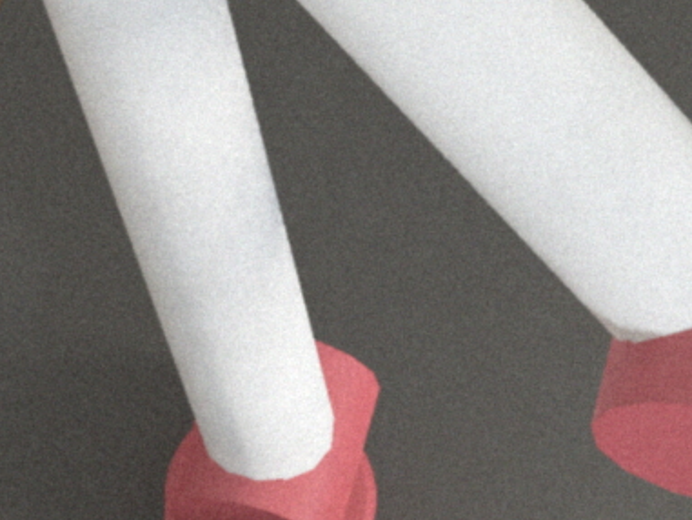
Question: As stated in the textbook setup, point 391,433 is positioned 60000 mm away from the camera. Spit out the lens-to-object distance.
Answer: That 60000 mm doesn't fit this picture. I'd estimate 1327 mm.

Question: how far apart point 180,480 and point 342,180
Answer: 218 mm

